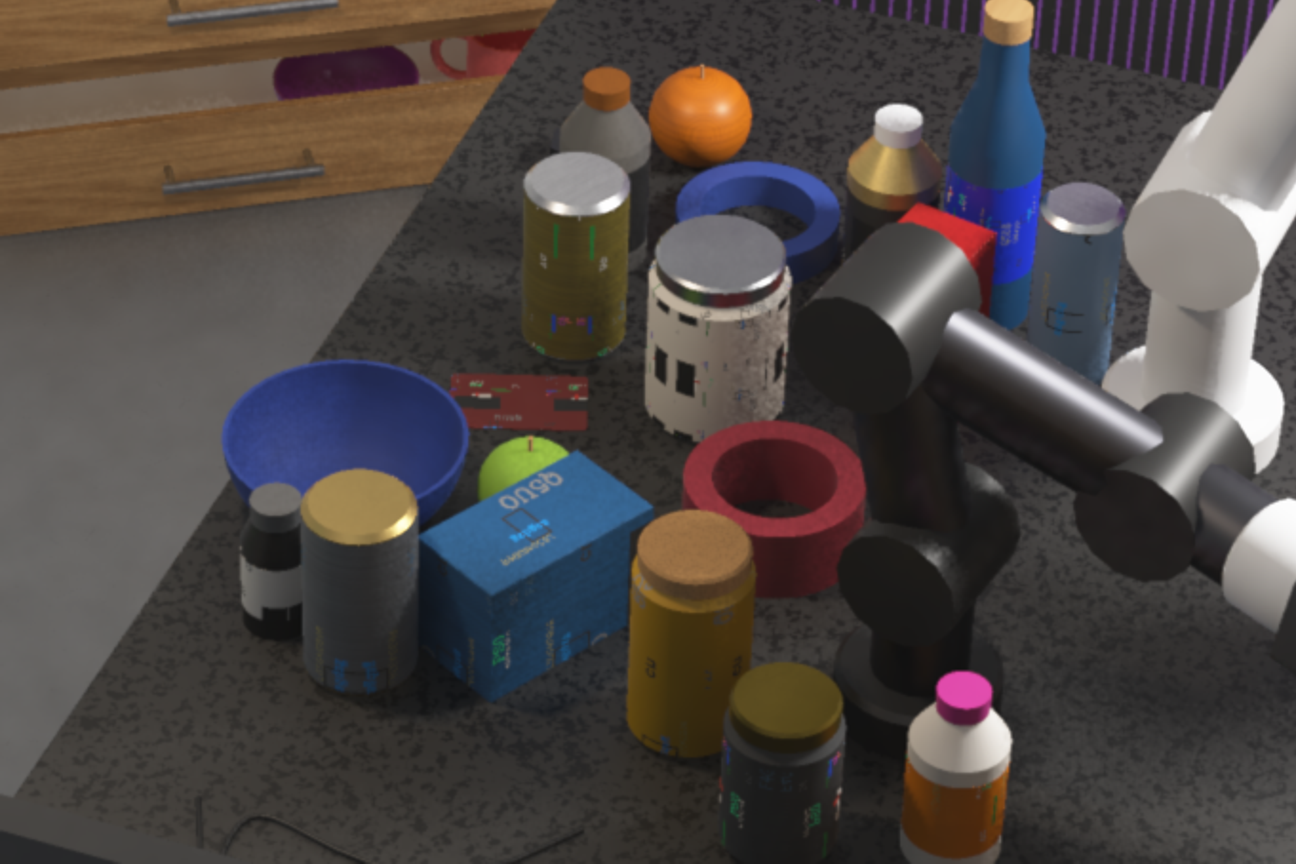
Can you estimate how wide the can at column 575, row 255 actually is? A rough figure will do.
Something like 6 cm.
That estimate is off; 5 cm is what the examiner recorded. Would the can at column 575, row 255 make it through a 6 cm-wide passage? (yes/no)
Yes
